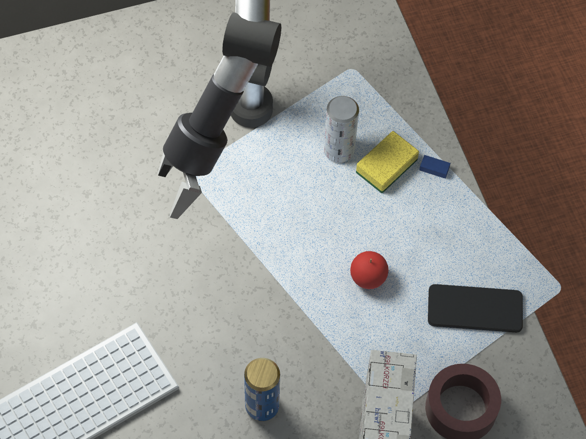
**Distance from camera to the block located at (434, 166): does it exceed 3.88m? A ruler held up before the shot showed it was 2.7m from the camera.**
no

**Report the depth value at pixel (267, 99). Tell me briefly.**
2.74m.

